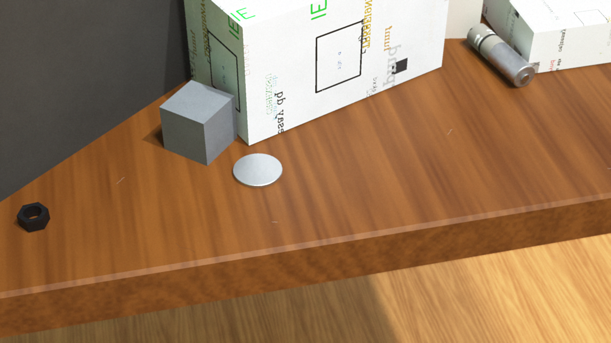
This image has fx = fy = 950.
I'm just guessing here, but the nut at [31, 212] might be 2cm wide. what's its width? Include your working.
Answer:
Distance: about 44.8 cm
Edge pixels: (17, 220), (48, 213)
Apparent size = sqrt((48 - 17)^2 + (220 - 213)^2) = 32 px
True size = distance * apparent size / focal length = 44.8 * 32 / 950 = 1.5 cm
